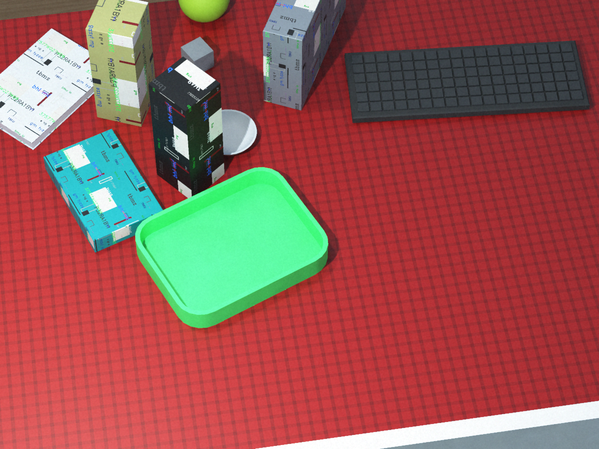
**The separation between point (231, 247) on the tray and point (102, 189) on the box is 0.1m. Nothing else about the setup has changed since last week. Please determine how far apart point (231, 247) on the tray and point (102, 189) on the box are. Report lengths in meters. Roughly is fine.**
0.1

